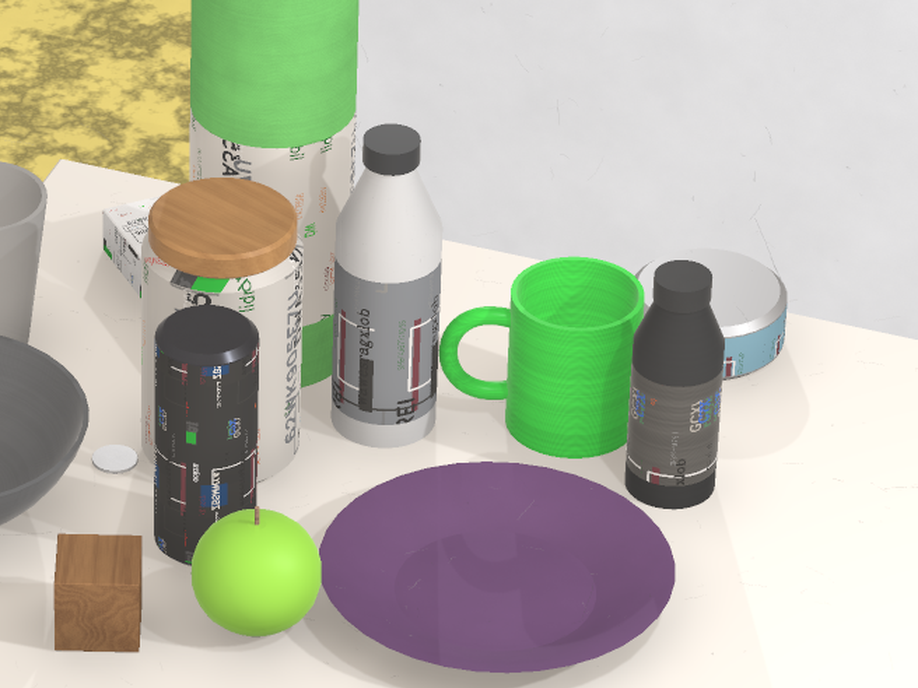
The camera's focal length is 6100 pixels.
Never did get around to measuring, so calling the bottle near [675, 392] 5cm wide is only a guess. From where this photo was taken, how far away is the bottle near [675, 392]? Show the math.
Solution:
Physical size ≈ 4.6 cm
Endpoints: (631, 381), (721, 387)
Size in the image = sqrt((721 - 631)^2 + (387 - 381)^2) = 90 px
Distance from the camera = focal length * physical size / size in the image = 6100 * 4.6 / 90 = 311.8 cm
